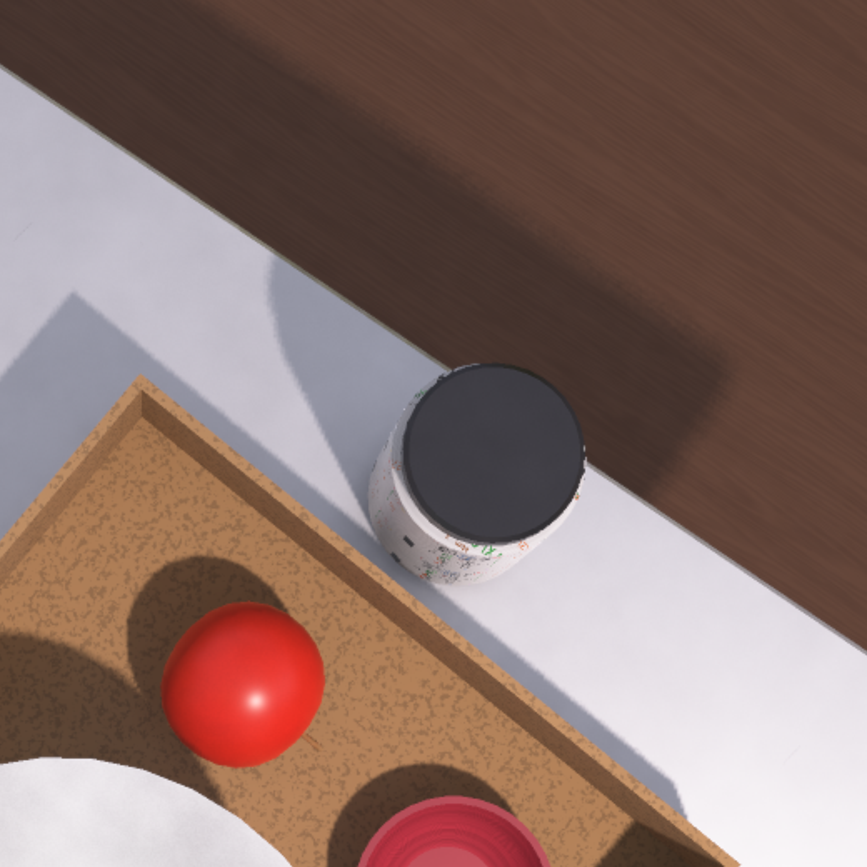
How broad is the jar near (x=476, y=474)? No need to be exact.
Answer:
My estimate is 7 cm.
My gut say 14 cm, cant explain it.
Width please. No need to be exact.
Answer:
Somewhere near 7 cm.
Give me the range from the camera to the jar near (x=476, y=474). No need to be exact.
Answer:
Around 112 cm.
